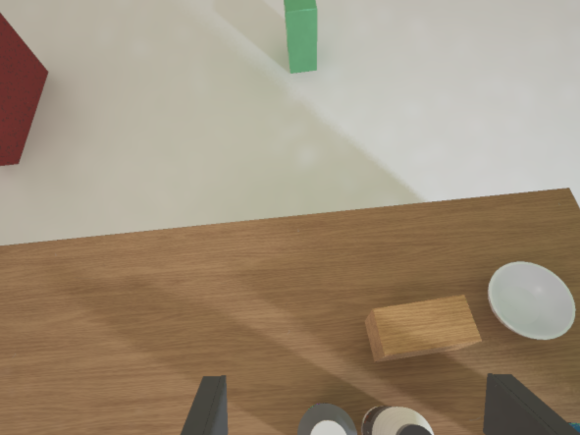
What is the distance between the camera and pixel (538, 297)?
Estimated at 18.4 in.
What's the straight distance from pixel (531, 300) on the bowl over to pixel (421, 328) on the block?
About 7.3 in apart.
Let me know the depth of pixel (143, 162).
I'd estimate 56.4 in.
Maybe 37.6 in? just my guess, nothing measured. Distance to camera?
Somewhere near 56.4 in.
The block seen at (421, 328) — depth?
15.5 in from the camera.
